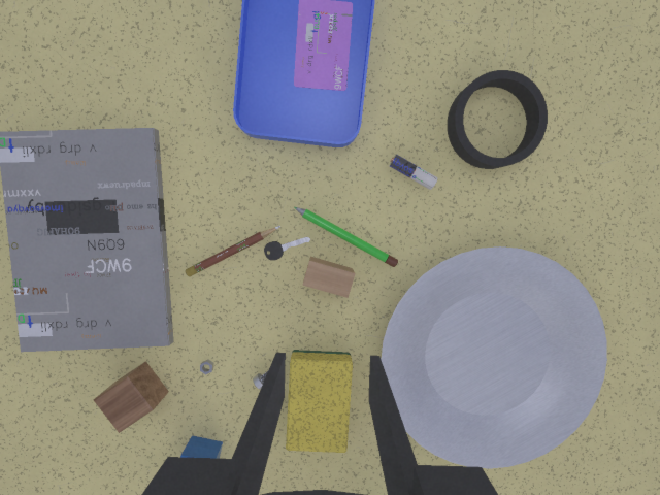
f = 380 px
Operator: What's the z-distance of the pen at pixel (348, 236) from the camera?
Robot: Approx. 39.2 centimetres.
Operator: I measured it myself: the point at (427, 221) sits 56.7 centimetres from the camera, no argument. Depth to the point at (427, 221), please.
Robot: 56.7 centimetres.
